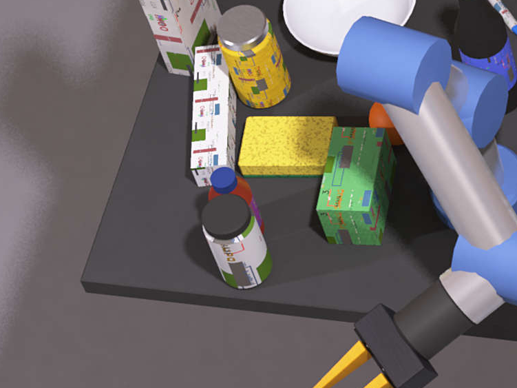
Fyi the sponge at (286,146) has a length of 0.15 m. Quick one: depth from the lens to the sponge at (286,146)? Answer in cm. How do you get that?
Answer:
Real size = 15.0 cm, as given
Edge pixels: (241, 147), (329, 147)
Size in pixels = 329 - 241 = 88 px
Focal length ~ 3130 px
Distance = focal length * real size / size in pixels = 3130 * 15.0 / 88 = 533.5 cm
